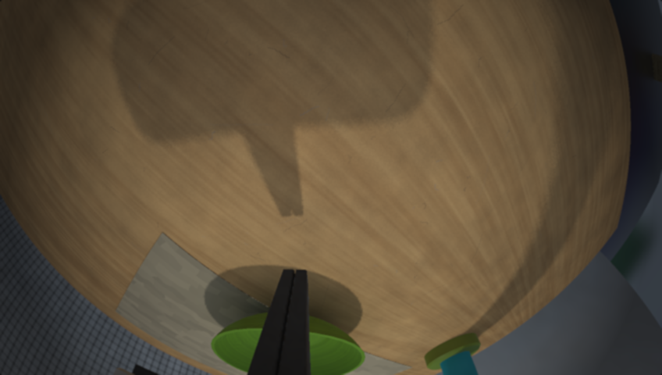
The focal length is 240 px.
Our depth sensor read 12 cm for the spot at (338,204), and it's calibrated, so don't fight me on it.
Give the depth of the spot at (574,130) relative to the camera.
approximately 10.4 cm
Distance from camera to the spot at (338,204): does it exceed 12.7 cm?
no
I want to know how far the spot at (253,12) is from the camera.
approximately 7.5 cm
